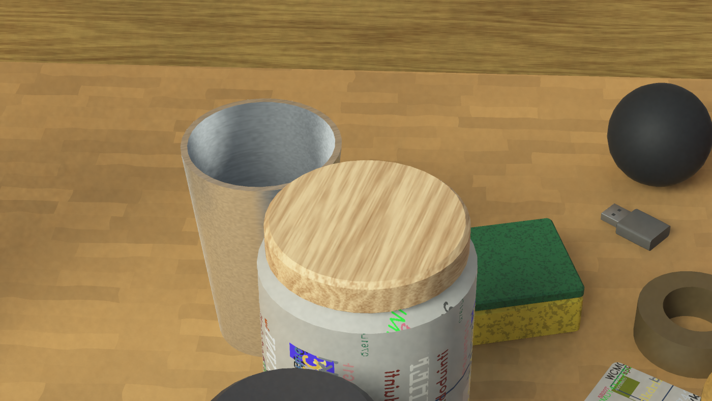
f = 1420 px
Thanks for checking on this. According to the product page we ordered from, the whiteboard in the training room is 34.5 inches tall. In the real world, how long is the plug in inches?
1.4
